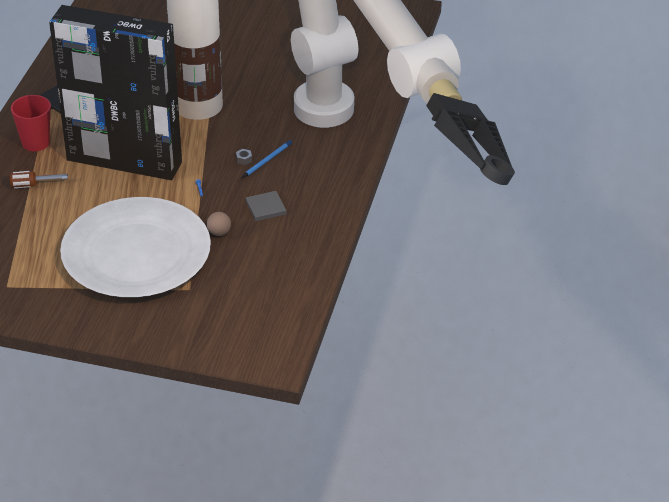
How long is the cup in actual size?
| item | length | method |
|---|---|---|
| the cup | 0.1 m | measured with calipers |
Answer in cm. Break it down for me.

Physical size: about 10.0 cm (given)
There's nothing to calculate: the length is 10.0 cm.
